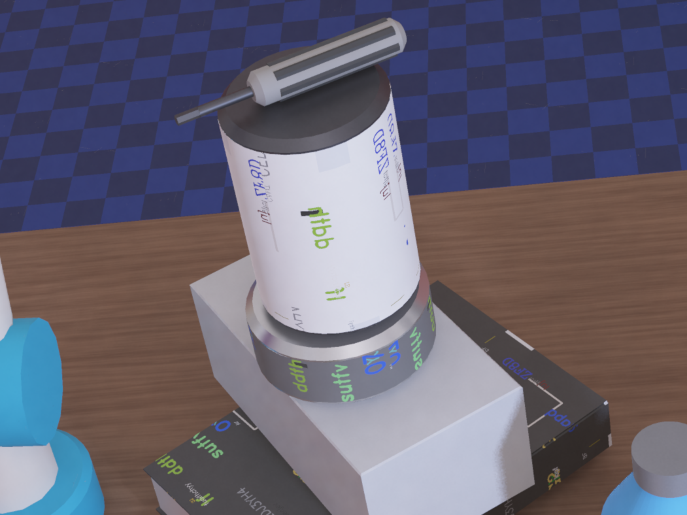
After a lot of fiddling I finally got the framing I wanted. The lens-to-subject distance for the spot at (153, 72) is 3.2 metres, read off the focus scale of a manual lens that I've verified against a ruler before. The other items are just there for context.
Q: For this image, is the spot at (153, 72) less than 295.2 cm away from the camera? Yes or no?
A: No.
